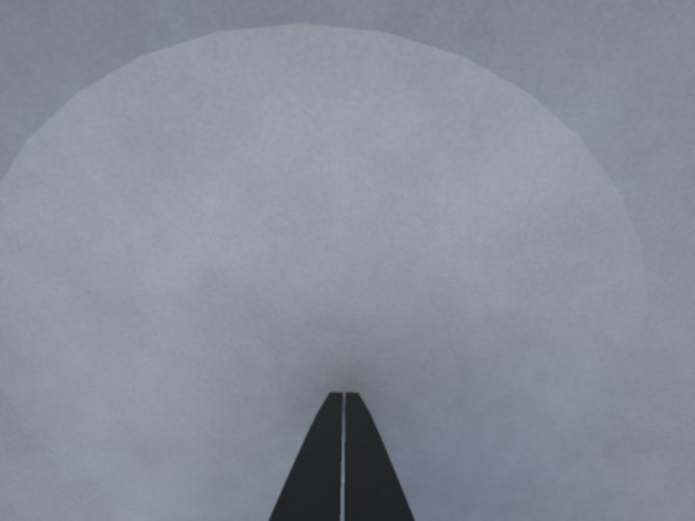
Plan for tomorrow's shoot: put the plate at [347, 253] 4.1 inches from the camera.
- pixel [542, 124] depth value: 2.7 inches.
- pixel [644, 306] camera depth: 3.3 inches.
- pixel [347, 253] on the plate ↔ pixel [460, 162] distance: 1 inch.
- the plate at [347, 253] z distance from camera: 3.1 inches.
